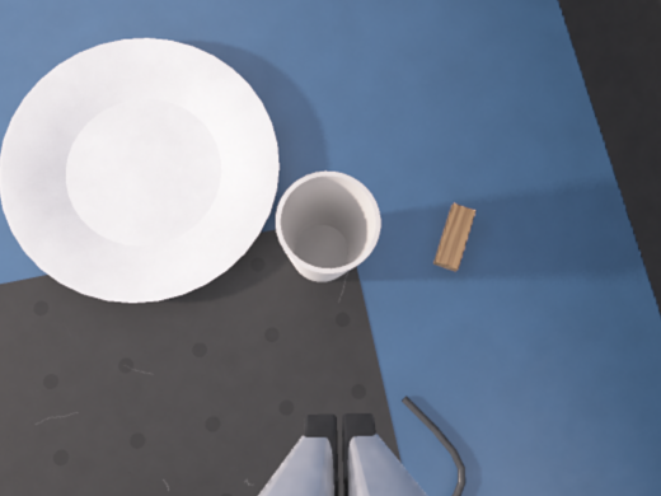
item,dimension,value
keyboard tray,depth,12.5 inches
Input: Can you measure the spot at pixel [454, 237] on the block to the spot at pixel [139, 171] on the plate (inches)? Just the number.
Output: 9.7
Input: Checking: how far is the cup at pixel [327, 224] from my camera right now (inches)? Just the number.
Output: 21
